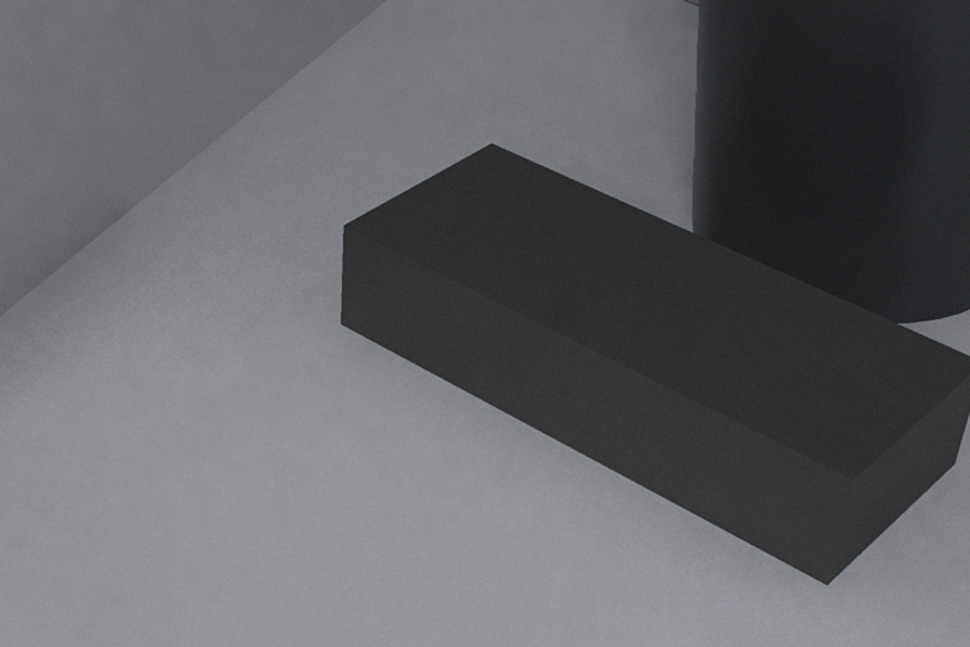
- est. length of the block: 9.9 cm
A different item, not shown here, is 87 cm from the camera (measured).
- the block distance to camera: 27.4 cm
